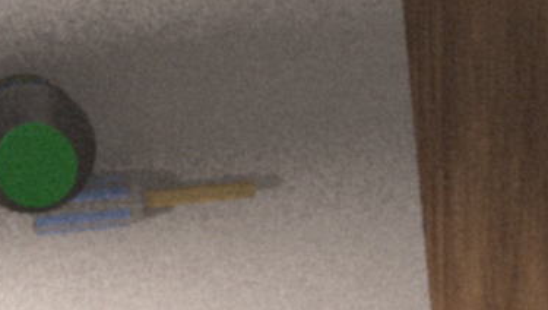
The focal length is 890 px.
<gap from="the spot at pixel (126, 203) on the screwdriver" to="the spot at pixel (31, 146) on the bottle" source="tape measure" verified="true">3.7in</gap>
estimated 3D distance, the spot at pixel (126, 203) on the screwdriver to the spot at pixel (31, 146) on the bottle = 3.7in
